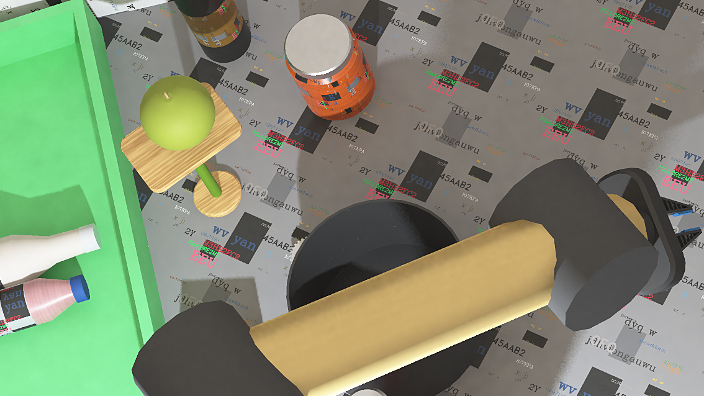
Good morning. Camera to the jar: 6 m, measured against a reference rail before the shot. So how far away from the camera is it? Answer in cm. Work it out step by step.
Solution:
Distance = 600.0 cm (given)
Answer: 600.0 cm
